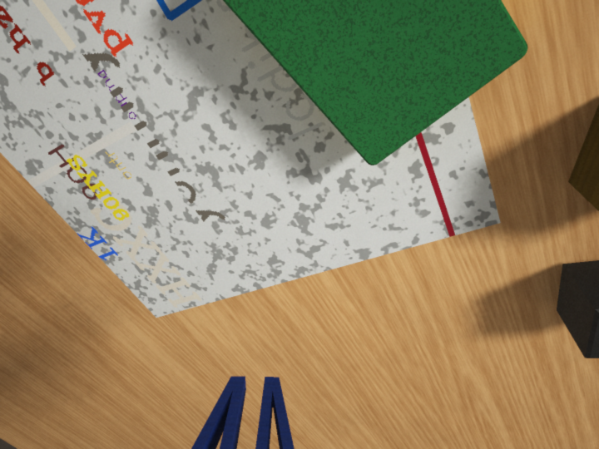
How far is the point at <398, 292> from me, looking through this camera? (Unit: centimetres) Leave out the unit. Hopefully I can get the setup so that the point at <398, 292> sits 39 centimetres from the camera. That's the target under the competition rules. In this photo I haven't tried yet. 22.3
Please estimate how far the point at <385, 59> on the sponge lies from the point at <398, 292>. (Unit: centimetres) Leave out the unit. 14.5
